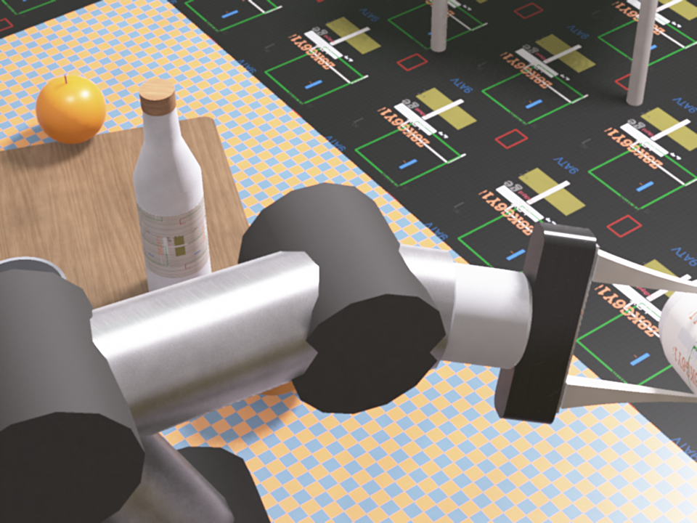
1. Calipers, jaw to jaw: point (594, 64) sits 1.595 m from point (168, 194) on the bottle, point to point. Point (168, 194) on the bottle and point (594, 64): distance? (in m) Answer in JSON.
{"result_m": 1.595}
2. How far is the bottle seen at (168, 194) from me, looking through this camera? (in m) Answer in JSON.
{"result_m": 1.307}
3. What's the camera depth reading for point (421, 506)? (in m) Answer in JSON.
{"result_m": 1.232}
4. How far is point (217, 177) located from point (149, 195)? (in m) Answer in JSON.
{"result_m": 0.235}
